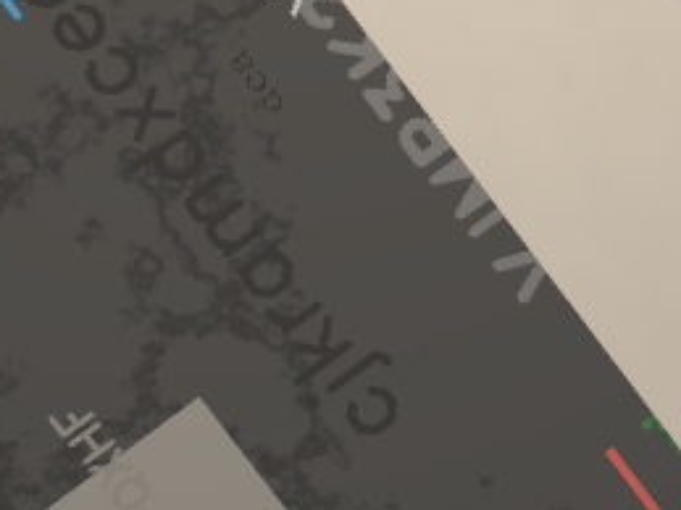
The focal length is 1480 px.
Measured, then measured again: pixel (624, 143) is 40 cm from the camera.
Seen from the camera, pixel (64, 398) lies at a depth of 39 cm.
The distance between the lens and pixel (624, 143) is 40 cm.
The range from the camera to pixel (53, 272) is 39 cm.
